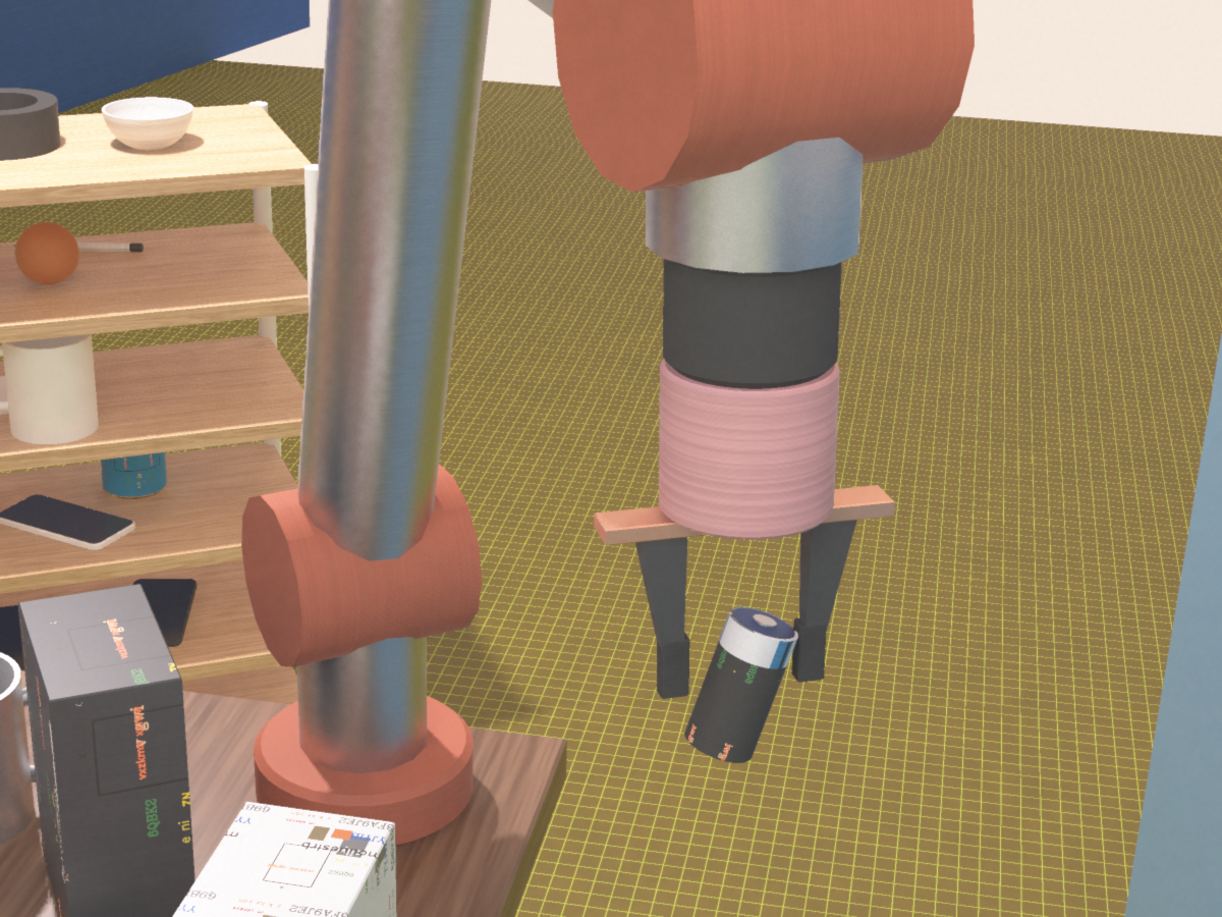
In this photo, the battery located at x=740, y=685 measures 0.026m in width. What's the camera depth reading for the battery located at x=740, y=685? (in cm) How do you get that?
Physical span = 2.6 cm (your figure)
Edges: (707, 672), (774, 698)
Span in pixels = √((774 − 707)² + (698 − 672)²) = 72 px
Focal length ≈ 2000 px
Depth = focal length × physical span ÷ span in pixels = 2000 × 2.6 ÷ 72 = 72.2 cm
